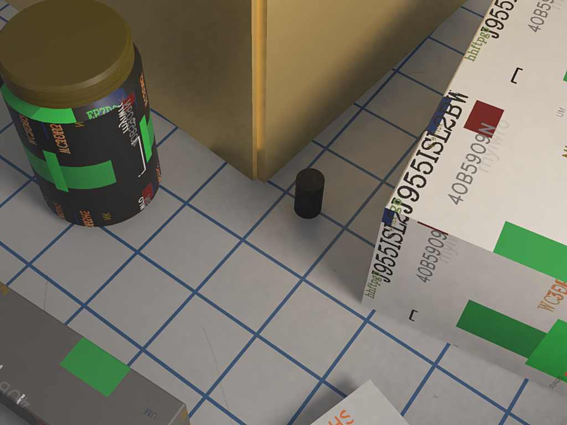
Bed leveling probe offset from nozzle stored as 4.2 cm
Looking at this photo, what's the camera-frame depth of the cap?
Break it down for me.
Physical span ≈ 1.6 cm
Opposite edges: (295, 192), (323, 194)
Apparent span = √((323 - 295)² + (194 - 192)²) = 28 px
Focal length ≈ 760 px
Distance from the camera = focal length · physical span / apparent span = 760 · 1.6 / 28 = 43.4 cm
